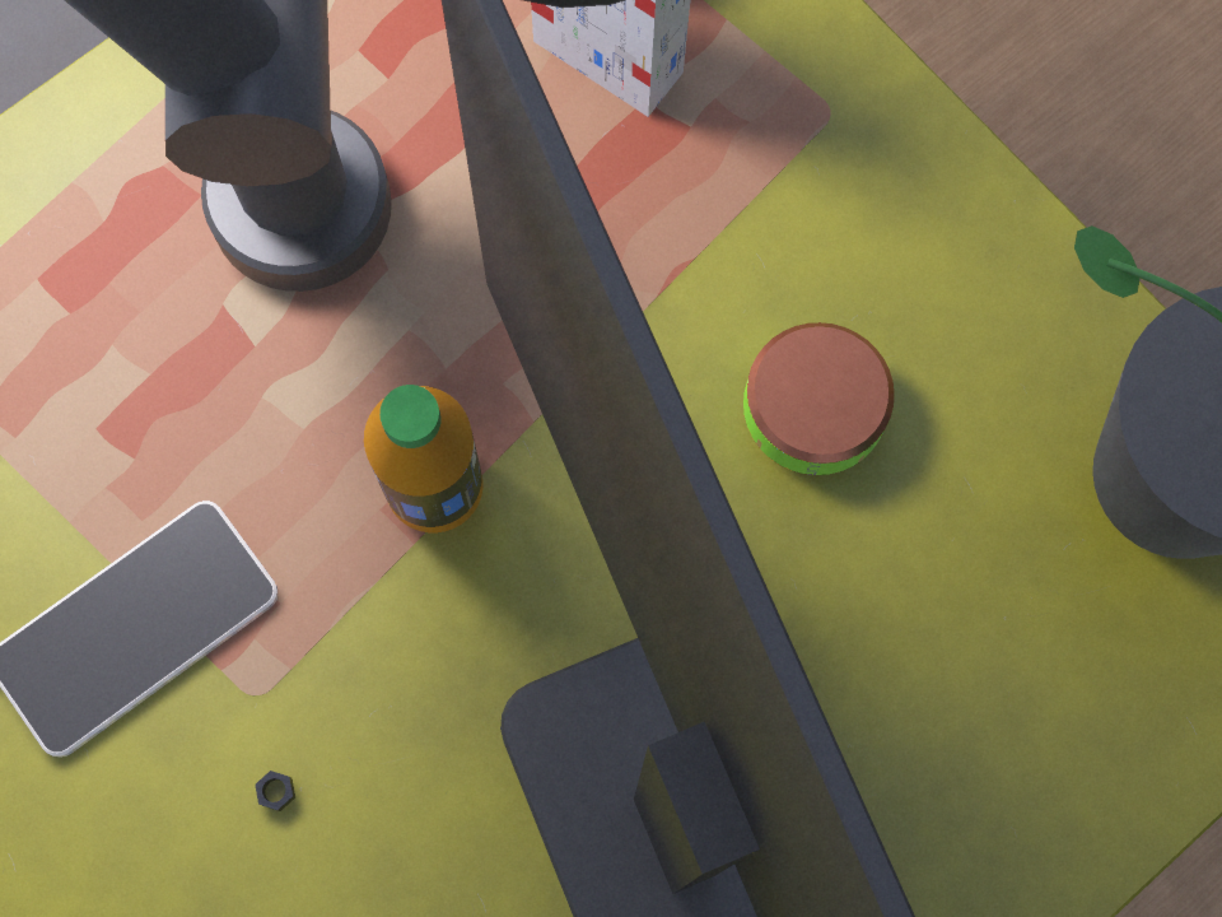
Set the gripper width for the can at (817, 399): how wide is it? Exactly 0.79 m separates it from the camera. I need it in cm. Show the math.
Depth ≈ 79.0 cm (from the question)
Opposite edges: (748, 375), (887, 422)
Span in pixels = √((887 − 748)² + (422 − 375)²) = 147 px
Focal length ≈ 1760 px
Real span = depth × span in pixels / focal length = 79.0 × 147 / 1760 = 6.6 cm
